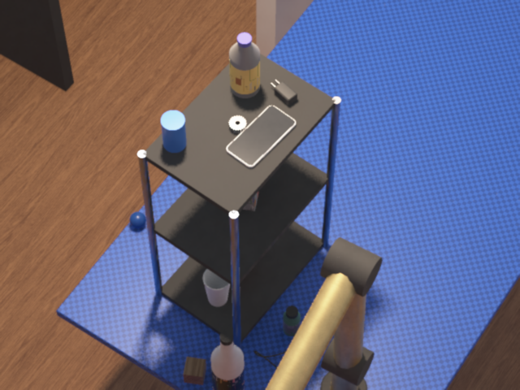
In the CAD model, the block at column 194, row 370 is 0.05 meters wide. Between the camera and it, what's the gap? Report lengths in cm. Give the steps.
Physical span = 5.0 cm (given)
Opposite edges: (184, 369), (204, 372)
Span in the image = √((204 − 184)² + (372 − 369)²) = 20 px
Focal length ≈ 1430 px
Distance from the camera = focal length × physical span ÷ span in the image = 1430 × 5.0 ÷ 20 = 357.5 cm
